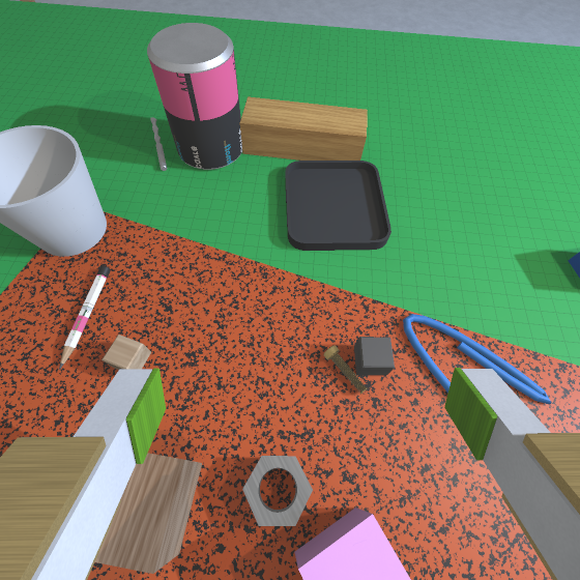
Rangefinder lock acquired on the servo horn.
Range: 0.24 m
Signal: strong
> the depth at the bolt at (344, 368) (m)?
0.27 m.
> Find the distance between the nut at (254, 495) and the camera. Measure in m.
0.22 m.
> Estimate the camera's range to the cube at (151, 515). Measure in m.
0.18 m.
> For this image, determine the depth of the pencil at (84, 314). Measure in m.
0.29 m.
